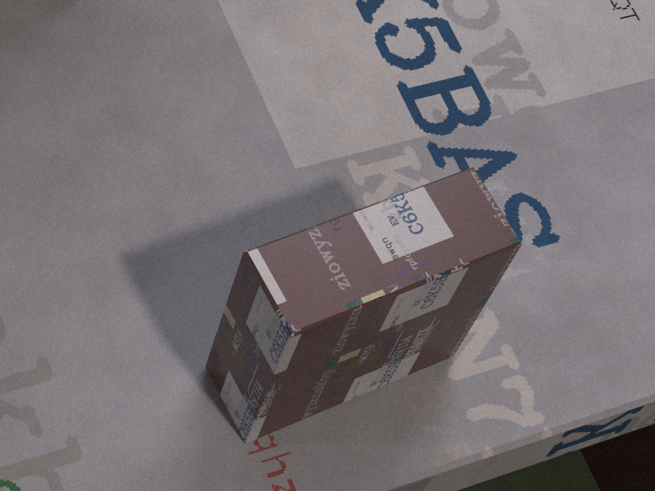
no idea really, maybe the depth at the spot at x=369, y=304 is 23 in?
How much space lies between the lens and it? 18.8 in
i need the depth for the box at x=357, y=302 18.7 in
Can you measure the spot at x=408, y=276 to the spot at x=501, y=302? 3.9 in
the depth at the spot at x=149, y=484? 20.4 in
